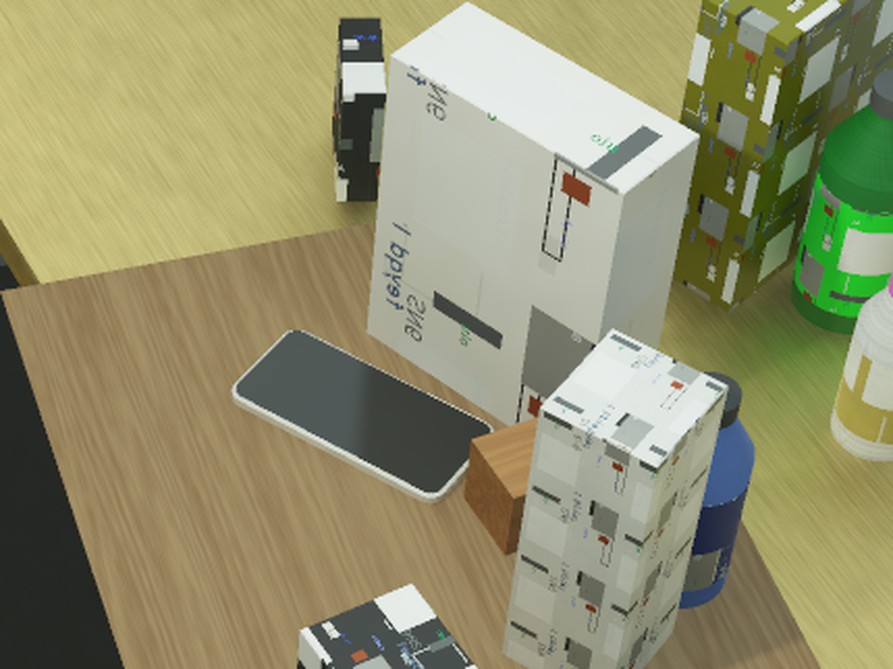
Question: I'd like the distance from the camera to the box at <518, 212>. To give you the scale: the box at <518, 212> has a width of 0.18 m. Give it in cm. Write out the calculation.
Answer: Actual size: about 18.0 cm, as given
Edge pixels: (379, 192), (676, 251)
Size in the image = sqrt((676 - 379)^2 + (251 - 192)^2) = 303 px
Focal length: about 2840 px
Depth = focal length * actual size / size in the image = 2840 * 18.0 / 303 = 168.7 cm
